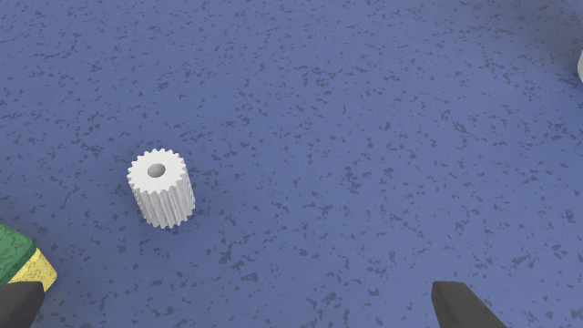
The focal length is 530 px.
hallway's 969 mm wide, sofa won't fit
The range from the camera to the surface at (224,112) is 246 mm.
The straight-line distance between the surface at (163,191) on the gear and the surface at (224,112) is 66 mm.
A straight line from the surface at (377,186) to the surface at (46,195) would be 136 mm long.
